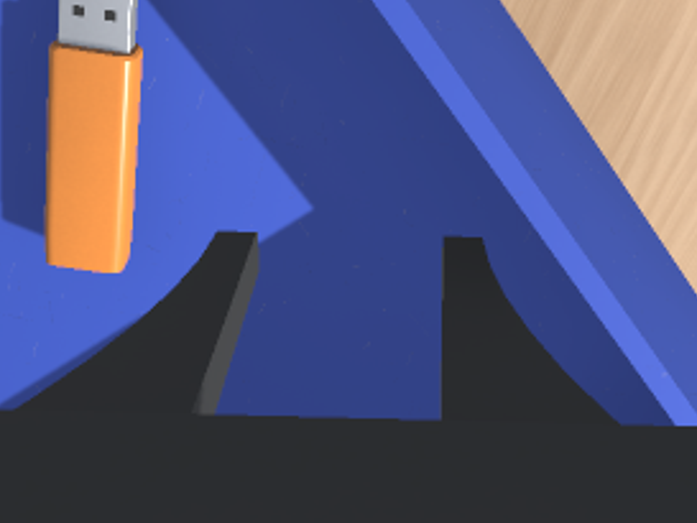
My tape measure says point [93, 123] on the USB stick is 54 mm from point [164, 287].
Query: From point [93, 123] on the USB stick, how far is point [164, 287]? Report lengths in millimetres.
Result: 54
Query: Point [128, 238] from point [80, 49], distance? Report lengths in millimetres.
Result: 53
